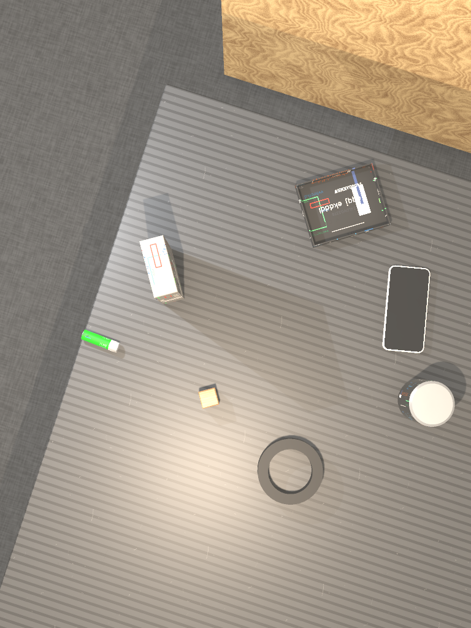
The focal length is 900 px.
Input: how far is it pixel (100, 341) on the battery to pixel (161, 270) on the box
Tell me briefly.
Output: They're about 0.23 m apart.
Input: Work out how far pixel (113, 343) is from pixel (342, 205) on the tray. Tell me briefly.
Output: That's roughly 0.47 m.
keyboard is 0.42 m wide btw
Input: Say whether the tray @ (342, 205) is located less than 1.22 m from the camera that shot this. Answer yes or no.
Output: no
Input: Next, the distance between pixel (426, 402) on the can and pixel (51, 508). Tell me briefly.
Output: ~0.66 m
